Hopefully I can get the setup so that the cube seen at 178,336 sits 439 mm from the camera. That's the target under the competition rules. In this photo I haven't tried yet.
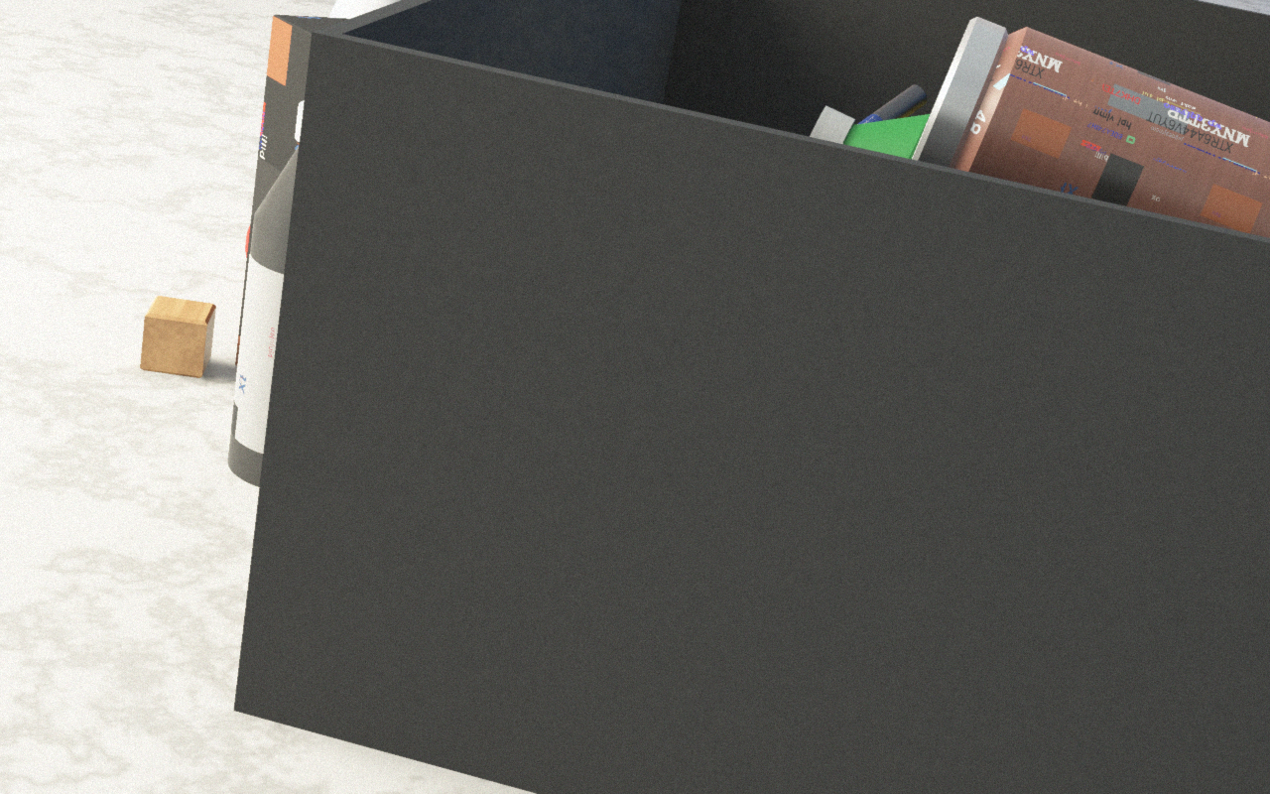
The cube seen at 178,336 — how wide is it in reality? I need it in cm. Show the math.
Distance from the camera: about 84.3 cm
Opposite edges: (143, 331), (212, 341)
Size in pixels = sqrt((212 - 143)^2 + (341 - 331)^2) = 70 px
Focal length: about 1870 px
Actual size = distance from the camera * size in pixels / focal length = 84.3 * 70 / 1870 = 3.2 cm
